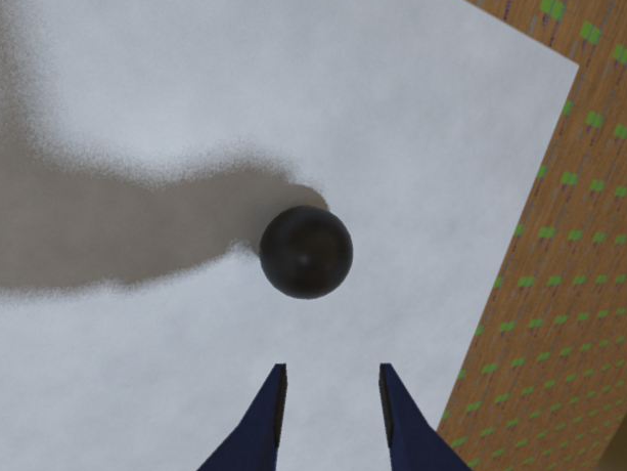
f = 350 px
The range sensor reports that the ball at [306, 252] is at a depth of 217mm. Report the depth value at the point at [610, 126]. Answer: That's 1849mm.
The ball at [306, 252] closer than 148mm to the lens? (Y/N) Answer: N
